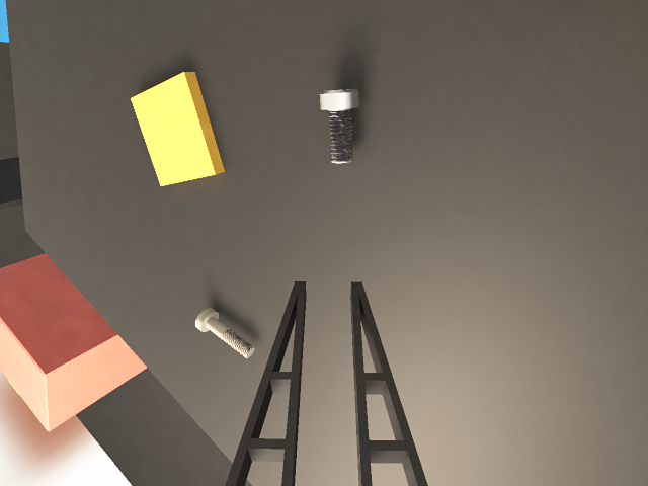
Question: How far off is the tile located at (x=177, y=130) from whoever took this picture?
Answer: Around 25.9 cm

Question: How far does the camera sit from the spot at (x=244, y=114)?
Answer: Around 23.4 cm

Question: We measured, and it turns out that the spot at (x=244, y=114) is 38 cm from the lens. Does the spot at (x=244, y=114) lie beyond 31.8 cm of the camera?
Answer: Yes

